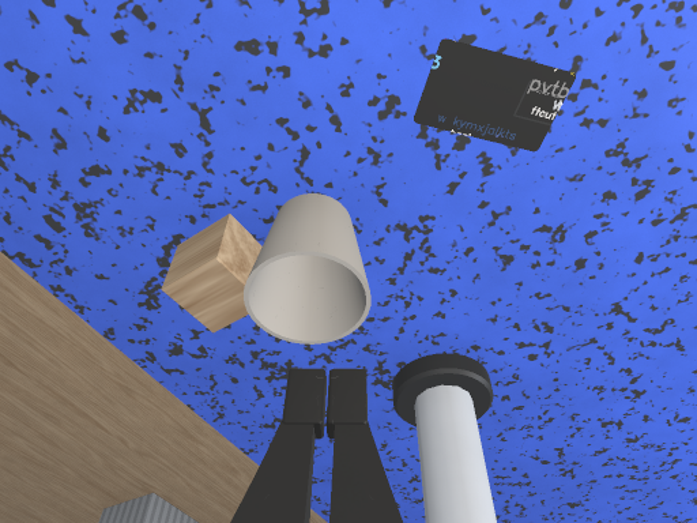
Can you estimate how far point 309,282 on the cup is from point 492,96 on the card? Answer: roughly 17.4 cm
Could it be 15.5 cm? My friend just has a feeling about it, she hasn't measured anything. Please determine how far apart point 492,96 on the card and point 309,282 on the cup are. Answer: Somewhere around 17.4 cm.
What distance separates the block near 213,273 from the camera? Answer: It's 37.2 cm away.
